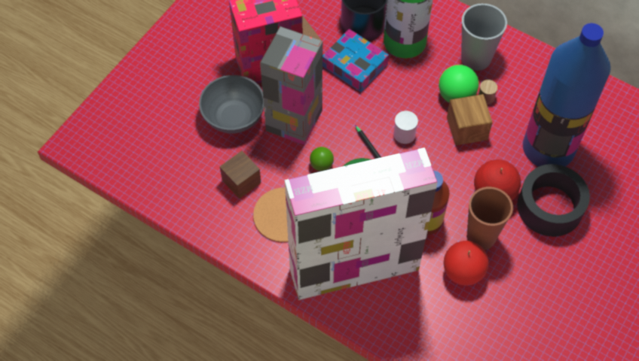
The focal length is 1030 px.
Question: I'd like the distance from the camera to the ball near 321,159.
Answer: about 1.6 m

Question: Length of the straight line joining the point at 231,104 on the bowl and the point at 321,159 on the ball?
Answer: about 0.2 m

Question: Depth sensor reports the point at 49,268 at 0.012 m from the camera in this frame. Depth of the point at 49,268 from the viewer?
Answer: 0.012 m can't be right. It looks like about 2.3 m.

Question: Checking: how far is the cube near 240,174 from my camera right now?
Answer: about 1.6 m

